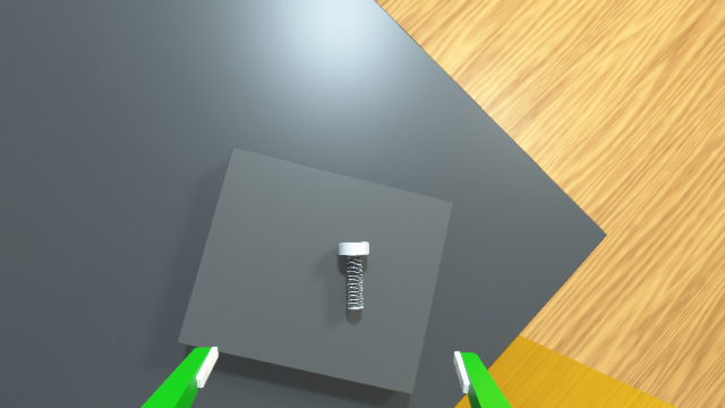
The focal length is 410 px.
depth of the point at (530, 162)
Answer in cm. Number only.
36.8
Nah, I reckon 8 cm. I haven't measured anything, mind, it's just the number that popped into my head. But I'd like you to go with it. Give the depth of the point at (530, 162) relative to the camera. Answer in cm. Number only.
36.8
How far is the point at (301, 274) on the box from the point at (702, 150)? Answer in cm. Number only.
143.9
